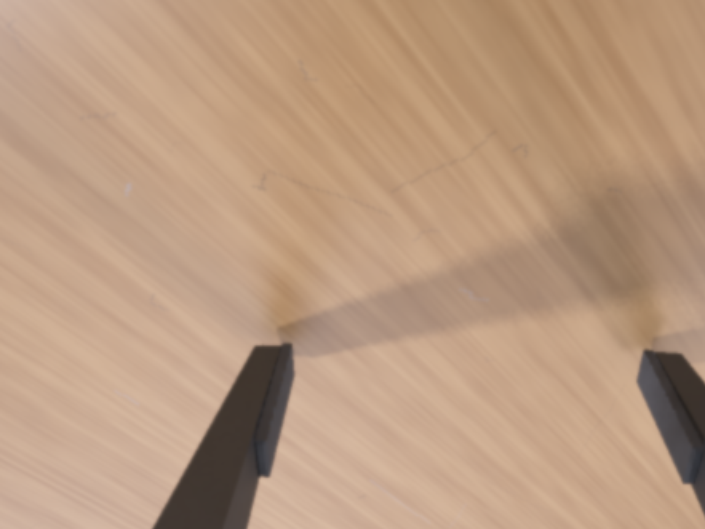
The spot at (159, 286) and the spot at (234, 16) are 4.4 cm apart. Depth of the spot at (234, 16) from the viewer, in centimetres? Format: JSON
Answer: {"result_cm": 8.2}
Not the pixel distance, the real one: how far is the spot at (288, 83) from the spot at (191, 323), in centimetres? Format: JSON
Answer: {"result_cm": 4.4}
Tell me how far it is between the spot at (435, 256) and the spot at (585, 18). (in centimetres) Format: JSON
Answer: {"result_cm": 3.8}
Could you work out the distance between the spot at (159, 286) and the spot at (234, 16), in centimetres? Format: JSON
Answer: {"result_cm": 4.4}
